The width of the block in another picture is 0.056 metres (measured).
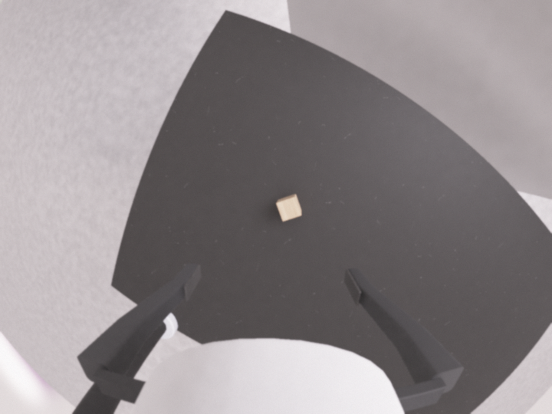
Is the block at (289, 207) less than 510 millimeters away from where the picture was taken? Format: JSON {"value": true}
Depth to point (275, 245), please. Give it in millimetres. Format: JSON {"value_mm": 472}
